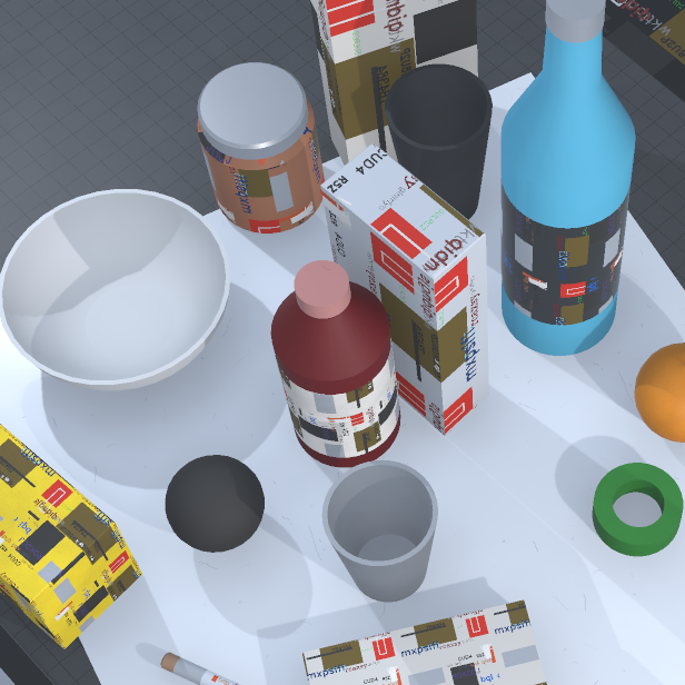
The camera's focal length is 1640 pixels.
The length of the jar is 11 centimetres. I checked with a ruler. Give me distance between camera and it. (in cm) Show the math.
True span = 11.0 cm (from the question)
Endpoints: (245, 64), (274, 231)
Span in pixels = √((274 − 245)² + (231 − 64)²) = 169 px
Depth = focal length × true span ÷ span in pixels = 1640 × 11.0 ÷ 169 = 106.7 cm
